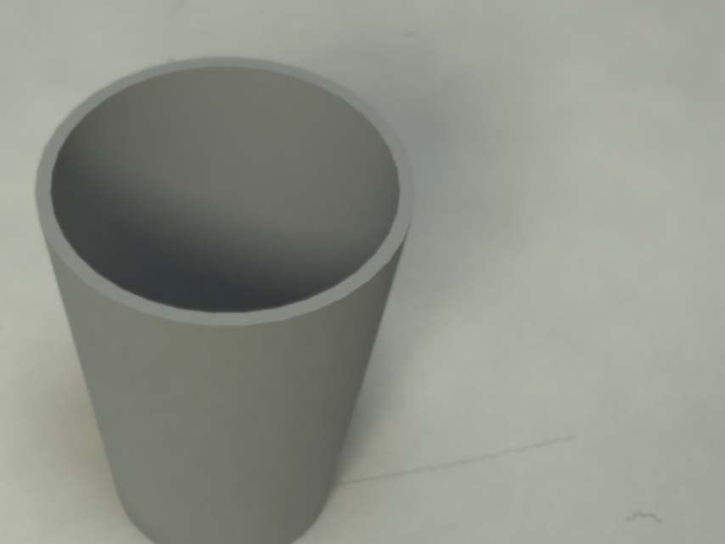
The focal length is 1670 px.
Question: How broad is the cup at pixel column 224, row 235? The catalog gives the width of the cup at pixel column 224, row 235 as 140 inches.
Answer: That 140 inches doesn't fit this picture. I'd estimate 2.7 inches.

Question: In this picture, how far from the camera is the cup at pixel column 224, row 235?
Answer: ~14.7 inches.

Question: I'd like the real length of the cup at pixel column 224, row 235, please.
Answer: ~4.2 inches.

